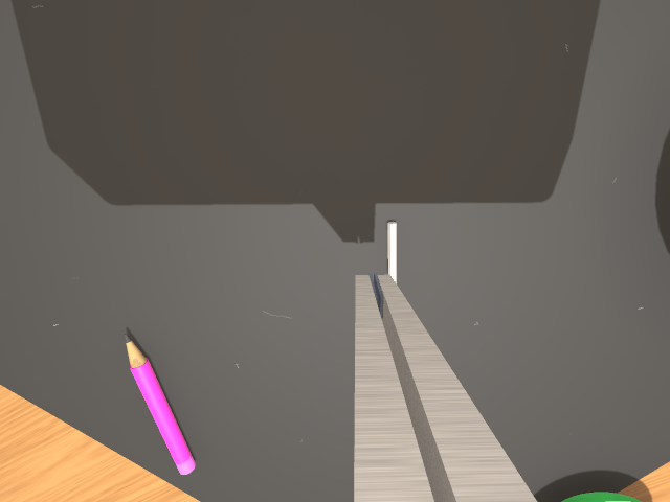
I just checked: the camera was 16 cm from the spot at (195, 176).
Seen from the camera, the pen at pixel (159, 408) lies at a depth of 19.3 cm.
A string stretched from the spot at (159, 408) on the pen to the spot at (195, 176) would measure 11.3 cm.
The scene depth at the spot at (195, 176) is 16 cm.
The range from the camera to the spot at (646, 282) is 18 cm.
